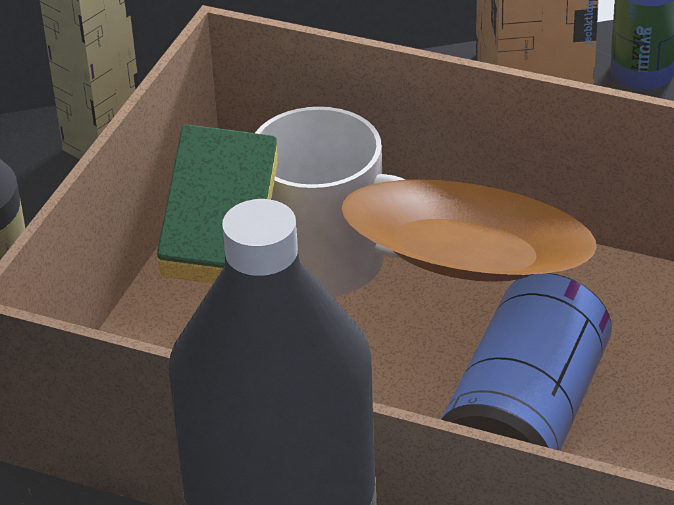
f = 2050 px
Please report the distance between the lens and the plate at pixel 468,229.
Roughly 119.5 cm
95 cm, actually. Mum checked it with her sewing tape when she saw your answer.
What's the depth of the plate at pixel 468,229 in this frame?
95 cm
